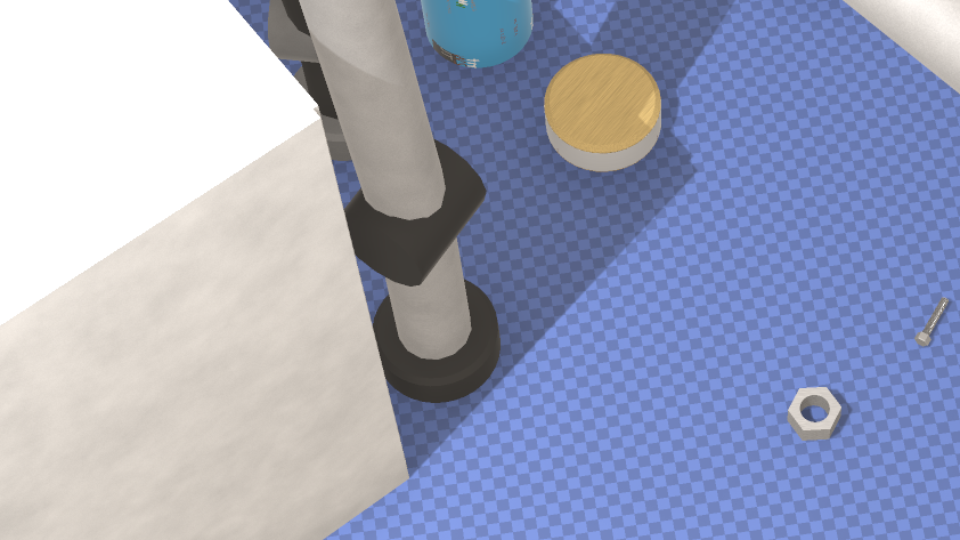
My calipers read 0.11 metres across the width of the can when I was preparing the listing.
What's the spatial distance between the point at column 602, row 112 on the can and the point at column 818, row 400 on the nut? It comes to 0.35 metres.
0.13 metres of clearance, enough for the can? yes
